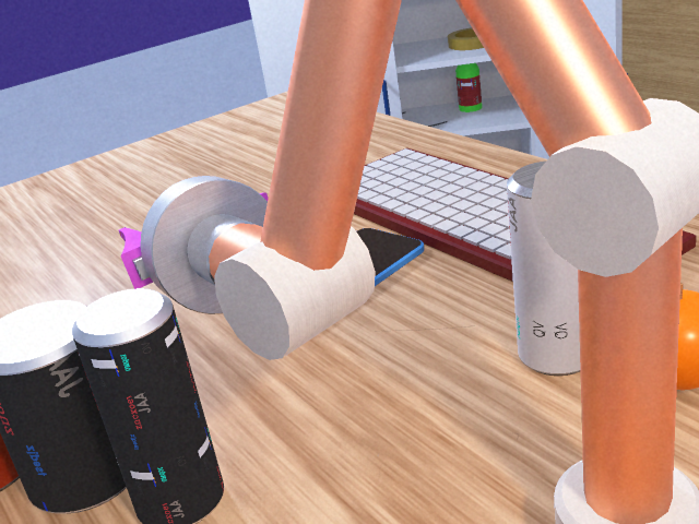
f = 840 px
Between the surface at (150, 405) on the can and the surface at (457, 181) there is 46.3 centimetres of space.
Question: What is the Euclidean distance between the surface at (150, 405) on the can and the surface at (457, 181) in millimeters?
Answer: 463 millimetres

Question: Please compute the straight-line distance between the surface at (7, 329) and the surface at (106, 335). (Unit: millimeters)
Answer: 107 millimetres

